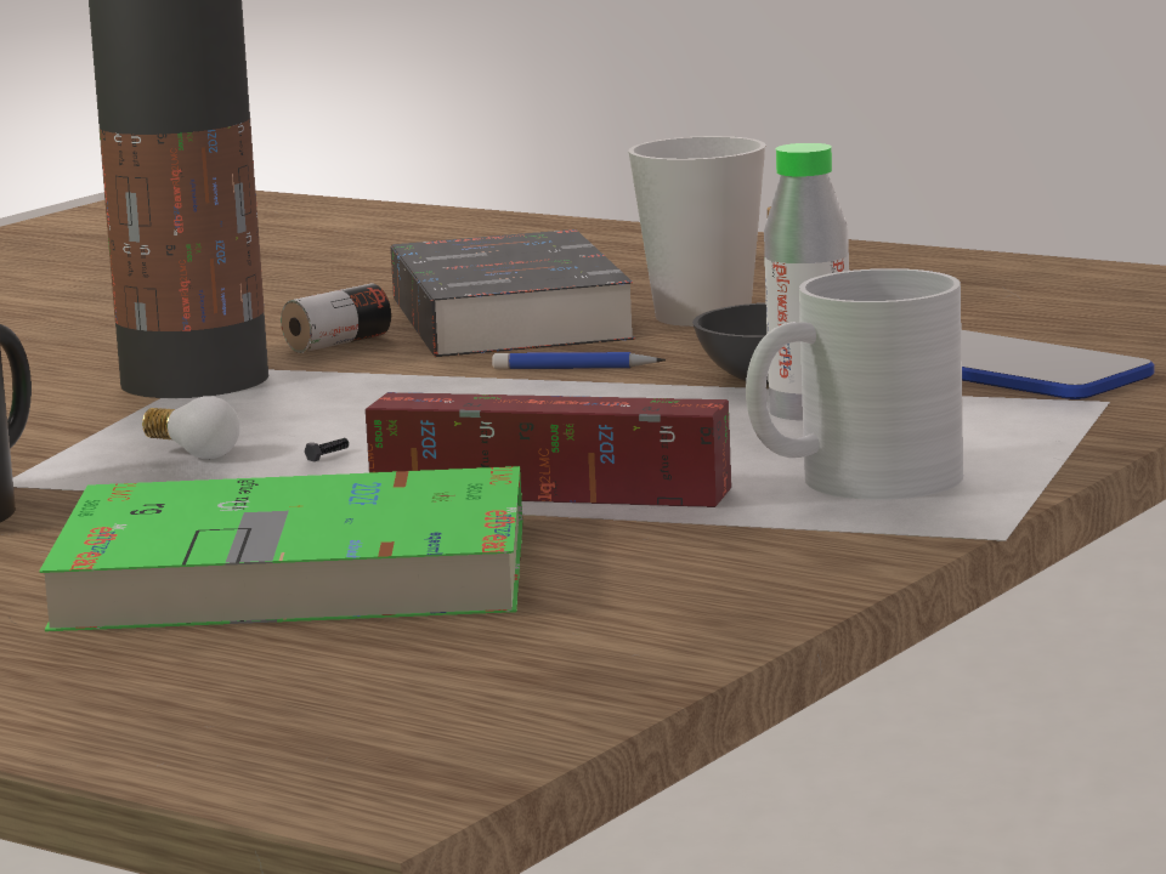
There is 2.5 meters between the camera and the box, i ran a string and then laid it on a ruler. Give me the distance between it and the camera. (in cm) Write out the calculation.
Depth = 250.0 cm (your figure)
No estimate is needed, so the answer is 250.0 cm.
